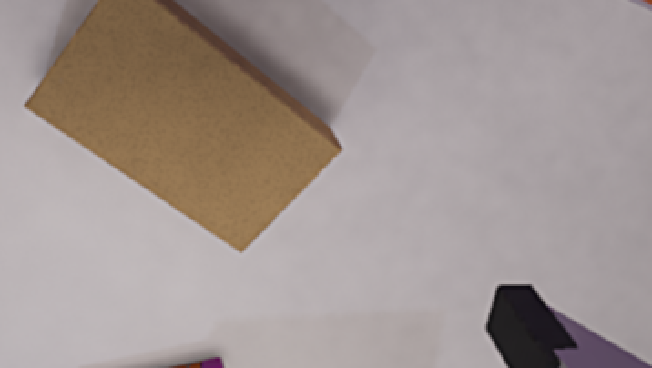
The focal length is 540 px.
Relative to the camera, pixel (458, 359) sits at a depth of 0.276 m.
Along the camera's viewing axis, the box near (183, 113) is 0.171 m out.
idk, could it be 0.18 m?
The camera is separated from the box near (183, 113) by 0.171 m.
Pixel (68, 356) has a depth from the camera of 0.234 m.
